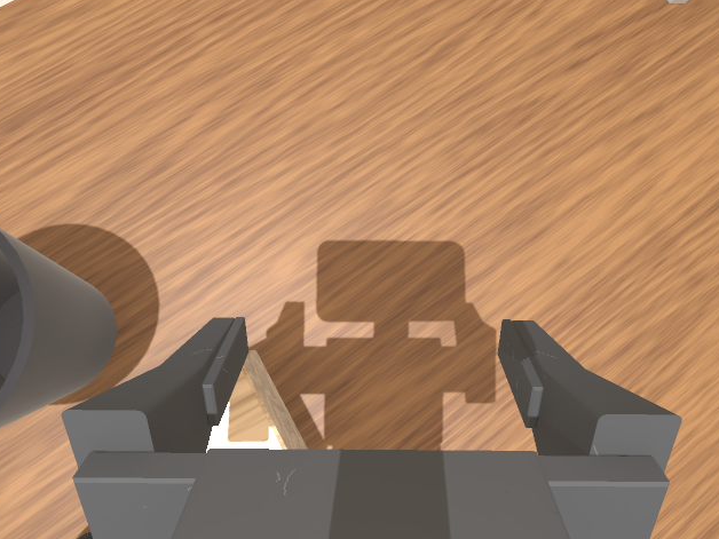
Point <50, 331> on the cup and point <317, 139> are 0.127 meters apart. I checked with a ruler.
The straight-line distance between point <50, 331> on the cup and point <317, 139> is 0.127 meters.
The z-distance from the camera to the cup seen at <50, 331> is 0.134 meters.
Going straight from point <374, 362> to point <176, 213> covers 0.102 meters.
